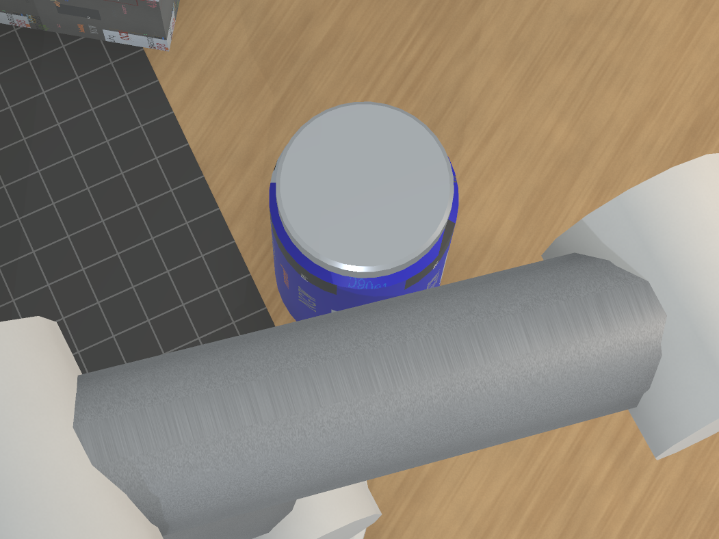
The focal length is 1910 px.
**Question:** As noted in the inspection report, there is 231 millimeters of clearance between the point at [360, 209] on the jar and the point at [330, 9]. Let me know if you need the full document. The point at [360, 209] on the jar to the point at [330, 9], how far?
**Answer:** 231 millimeters

